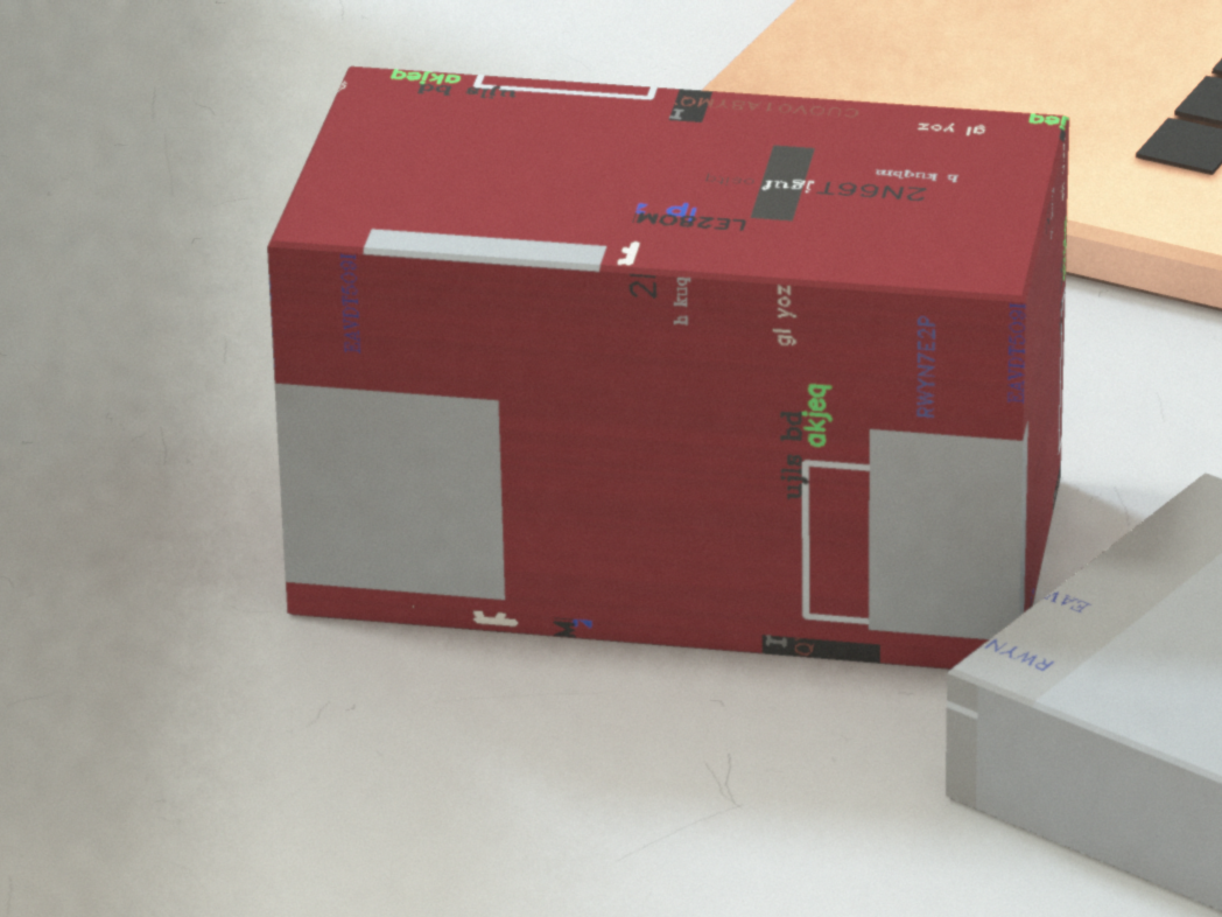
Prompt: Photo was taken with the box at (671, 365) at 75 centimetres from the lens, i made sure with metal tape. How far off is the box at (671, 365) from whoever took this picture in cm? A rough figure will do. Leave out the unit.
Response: 75

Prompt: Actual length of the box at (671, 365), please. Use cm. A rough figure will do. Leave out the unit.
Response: 10

